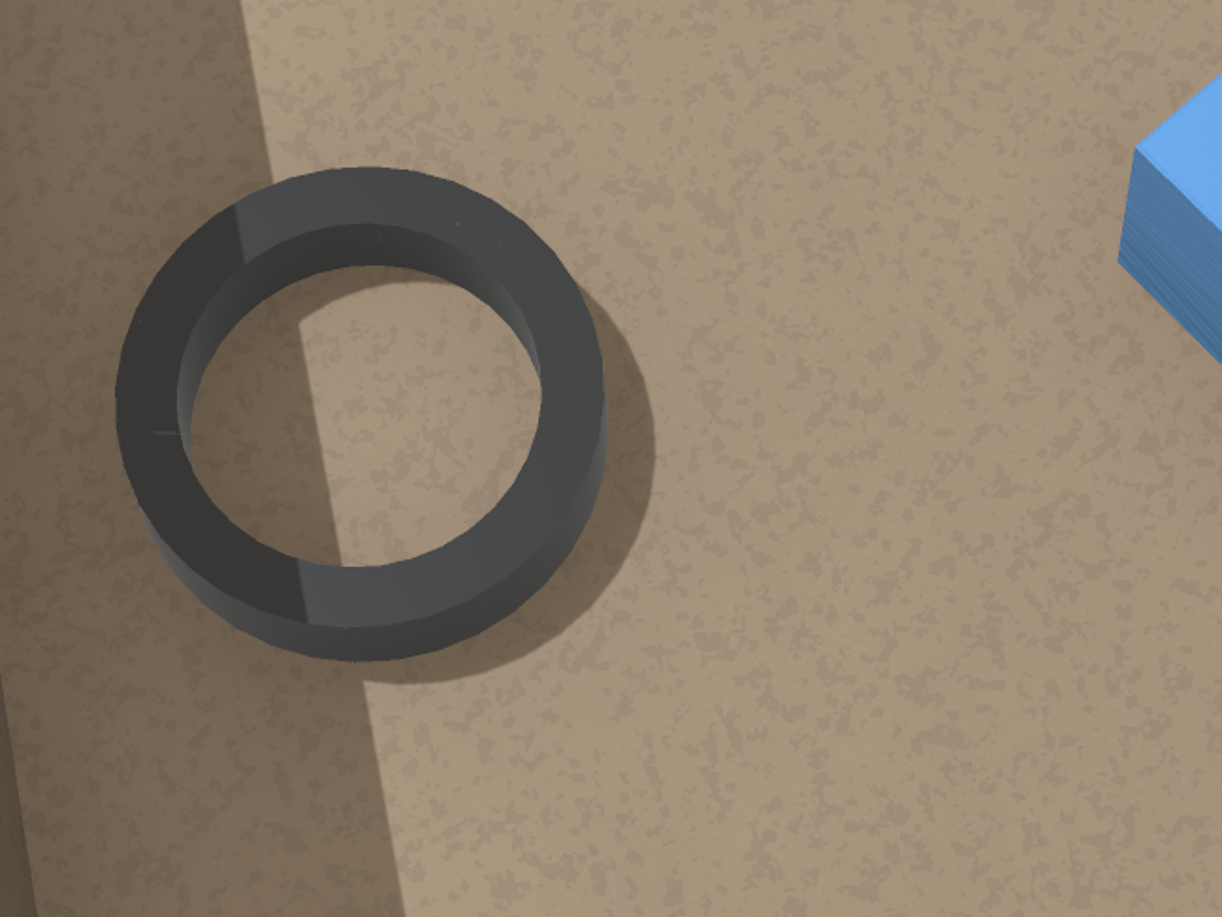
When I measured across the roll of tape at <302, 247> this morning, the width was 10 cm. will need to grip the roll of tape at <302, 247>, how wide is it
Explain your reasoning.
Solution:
True size ~ 10.0 cm, as given
So the width is 10.0 cm.
